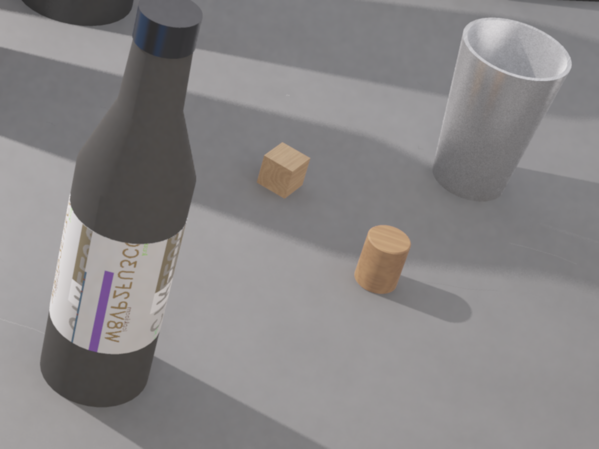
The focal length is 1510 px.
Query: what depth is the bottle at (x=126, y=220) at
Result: about 28.8 inches
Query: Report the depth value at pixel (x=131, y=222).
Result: about 28.9 inches
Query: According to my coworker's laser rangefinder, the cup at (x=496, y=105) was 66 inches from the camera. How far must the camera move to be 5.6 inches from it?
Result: 60.4 inches
